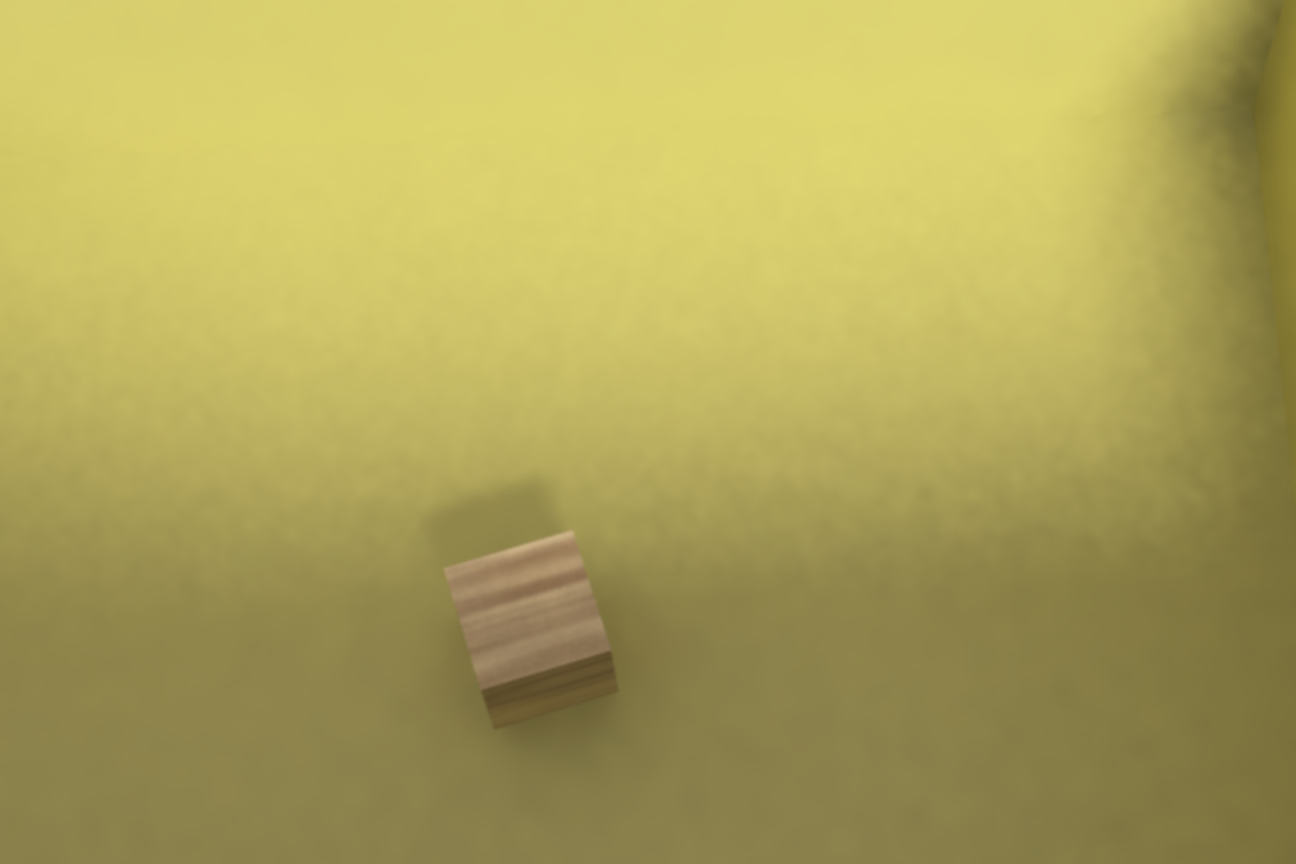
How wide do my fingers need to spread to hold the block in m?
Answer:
0.019m wide.
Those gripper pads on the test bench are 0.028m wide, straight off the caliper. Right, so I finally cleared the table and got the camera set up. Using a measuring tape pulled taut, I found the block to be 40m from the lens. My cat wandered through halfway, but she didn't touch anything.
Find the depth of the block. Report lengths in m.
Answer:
Roughly 0.418m. The 40m figure must have the wrong number or unit.
